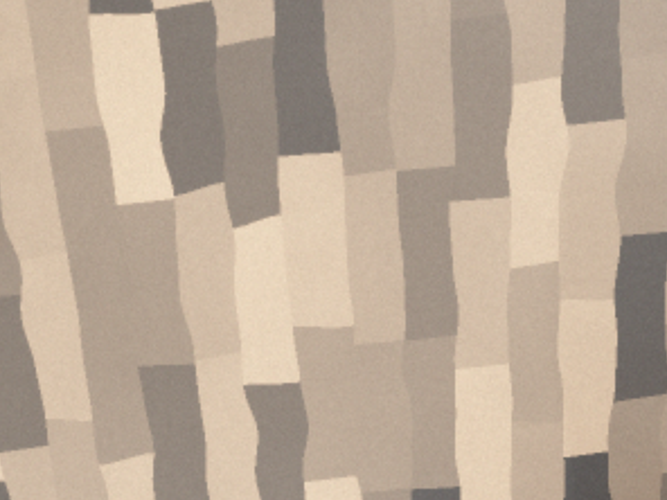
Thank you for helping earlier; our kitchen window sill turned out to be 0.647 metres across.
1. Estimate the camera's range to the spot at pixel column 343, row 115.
about 0.196 metres
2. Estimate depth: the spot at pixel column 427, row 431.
about 0.22 metres
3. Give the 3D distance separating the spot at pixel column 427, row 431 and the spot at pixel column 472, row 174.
about 0.049 metres
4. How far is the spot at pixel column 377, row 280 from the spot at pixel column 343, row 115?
about 0.03 metres
